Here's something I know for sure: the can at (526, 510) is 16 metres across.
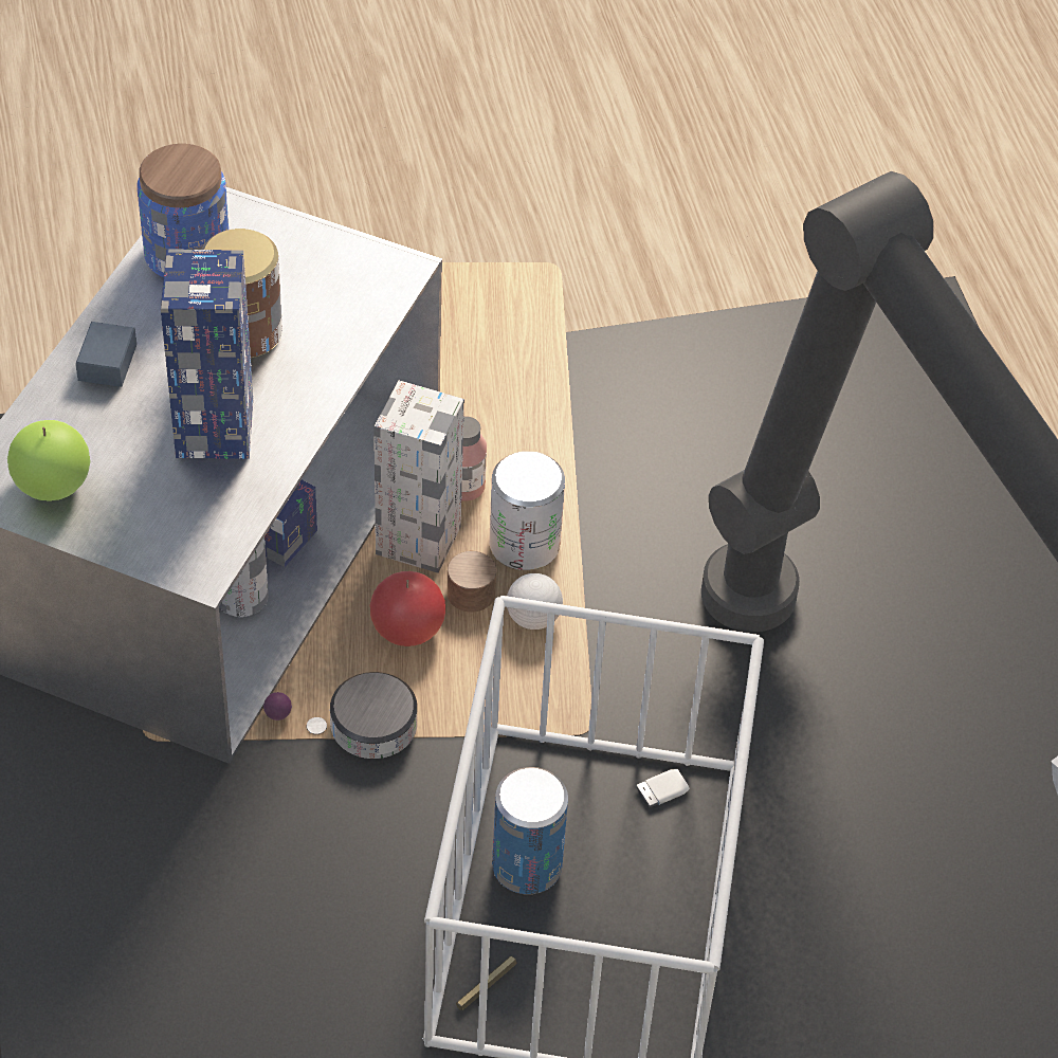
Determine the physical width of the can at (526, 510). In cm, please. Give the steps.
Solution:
16 metres can't be right, so I'll go by the picture.
Depth ≈ 262.1 cm
Endpoints: (490, 509), (562, 512)
Span in the image = sqrt((562 - 490)^2 + (512 - 509)^2) = 72 px
Focal length ≈ 2600 px
Actual span = depth * span in the image / focal length = 262.1 * 72 / 2600 = 7.3 cm
